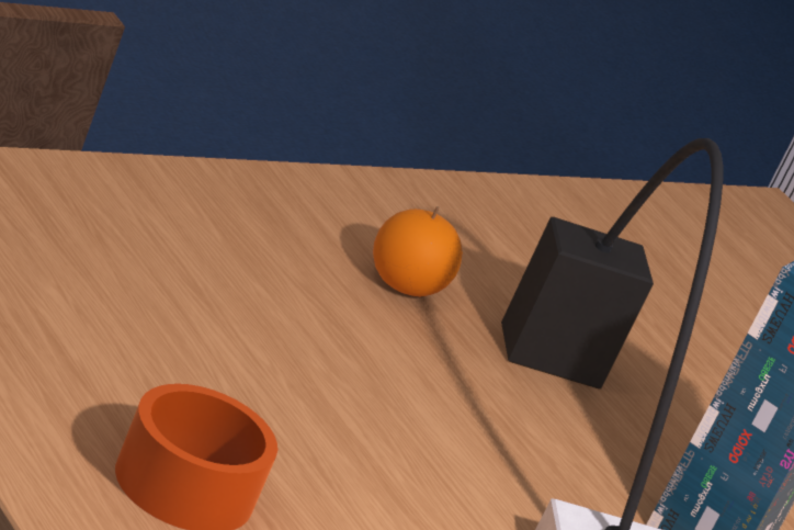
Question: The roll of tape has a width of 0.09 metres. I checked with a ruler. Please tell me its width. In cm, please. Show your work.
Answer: Actual size = 9.0 cm (as stated)
So the width is 9.0 cm.
